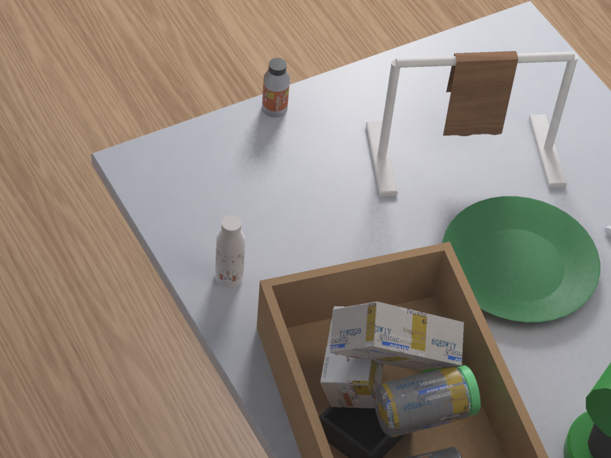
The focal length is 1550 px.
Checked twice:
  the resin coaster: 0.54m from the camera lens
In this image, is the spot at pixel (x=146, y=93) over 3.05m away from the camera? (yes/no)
Yes.
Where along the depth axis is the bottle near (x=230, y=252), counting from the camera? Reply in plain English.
2.34m from the camera.
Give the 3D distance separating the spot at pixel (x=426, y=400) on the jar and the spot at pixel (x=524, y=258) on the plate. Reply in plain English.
Just about 0.43m.
